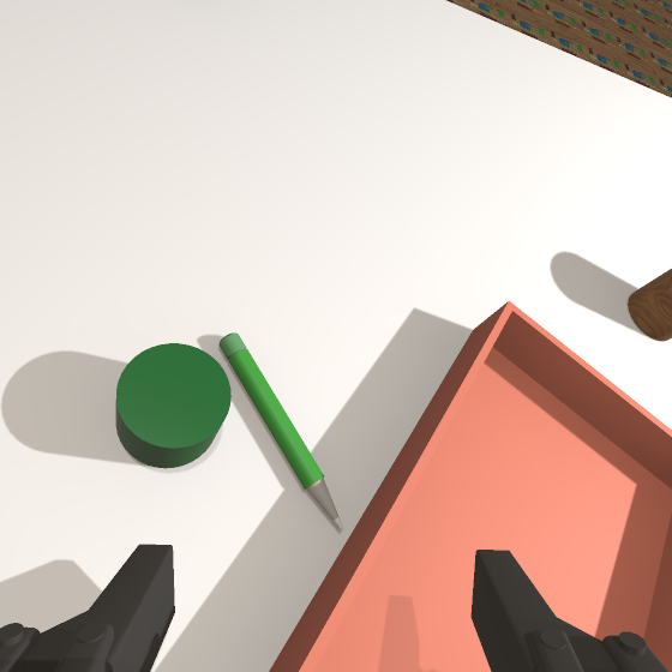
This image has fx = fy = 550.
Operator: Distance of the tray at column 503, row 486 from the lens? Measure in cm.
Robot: Relative to the camera, the tray at column 503, row 486 sits at a depth of 23.9 cm.
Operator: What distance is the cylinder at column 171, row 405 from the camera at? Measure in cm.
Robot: Seen from the camera, the cylinder at column 171, row 405 lies at a depth of 18 cm.
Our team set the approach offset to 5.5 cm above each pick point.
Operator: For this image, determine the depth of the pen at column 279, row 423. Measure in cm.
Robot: The distance between the lens and the pen at column 279, row 423 is 21 cm.
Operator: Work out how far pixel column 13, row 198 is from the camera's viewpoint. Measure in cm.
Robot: The distance from the camera to pixel column 13, row 198 is 22.3 cm.
